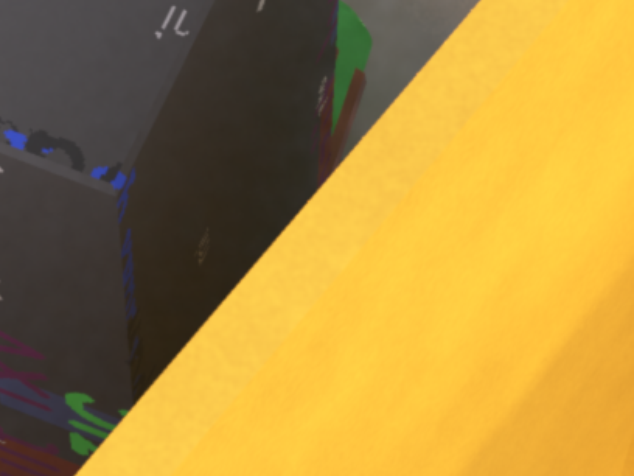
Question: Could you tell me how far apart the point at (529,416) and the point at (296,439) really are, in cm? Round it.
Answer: About 9 cm.

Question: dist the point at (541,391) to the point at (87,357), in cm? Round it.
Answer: About 5 cm.

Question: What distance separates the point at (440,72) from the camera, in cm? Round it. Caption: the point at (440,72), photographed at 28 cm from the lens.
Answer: 28 cm.

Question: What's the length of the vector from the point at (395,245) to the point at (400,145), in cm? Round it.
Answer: About 1 cm.

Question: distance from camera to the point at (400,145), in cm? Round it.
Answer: About 28 cm.

